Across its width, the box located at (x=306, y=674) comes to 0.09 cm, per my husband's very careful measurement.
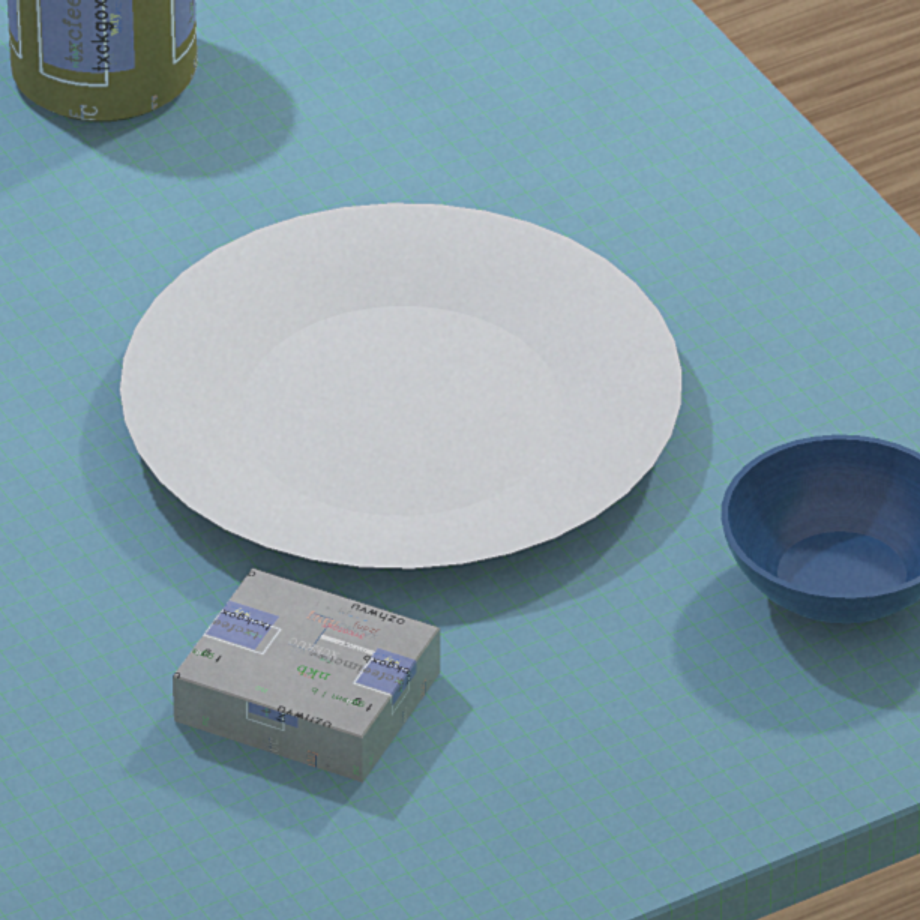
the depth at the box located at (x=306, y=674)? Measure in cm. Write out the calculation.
0.09 cm can't be right, so I'll go by the picture.
Actual size ≈ 9.5 cm
Edges: (200, 640), (413, 709)
Size in the image = √((413 - 200)² + (709 - 640)²) = 224 px
Focal length ≈ 7860 px
Depth = focal length × actual size / size in the image = 7860 × 9.5 / 224 = 333.3 cm
